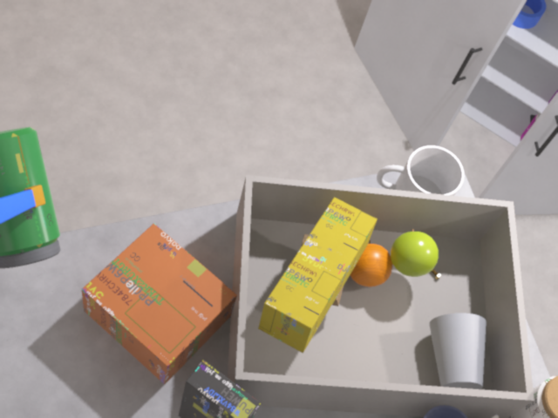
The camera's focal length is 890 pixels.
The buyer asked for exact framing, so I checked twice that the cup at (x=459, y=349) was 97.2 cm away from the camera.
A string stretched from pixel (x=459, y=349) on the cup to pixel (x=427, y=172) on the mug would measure 24.9 cm.
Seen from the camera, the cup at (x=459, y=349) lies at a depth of 97.2 cm.
